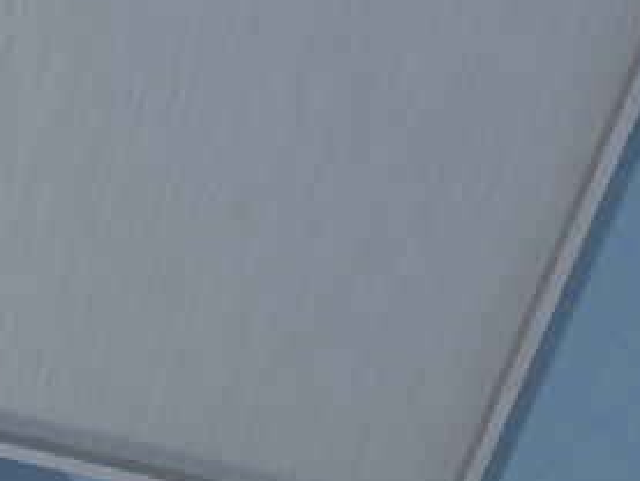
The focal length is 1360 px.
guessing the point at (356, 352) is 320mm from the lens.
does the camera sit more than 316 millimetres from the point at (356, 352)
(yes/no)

Yes.

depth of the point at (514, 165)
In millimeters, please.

405 millimetres.

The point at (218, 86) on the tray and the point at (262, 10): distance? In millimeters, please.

25 millimetres.

